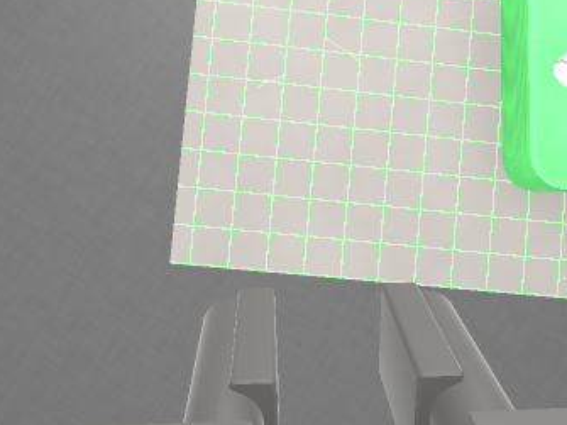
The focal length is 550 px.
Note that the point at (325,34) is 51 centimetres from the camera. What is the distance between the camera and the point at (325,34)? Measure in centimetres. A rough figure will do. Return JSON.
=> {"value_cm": 51}
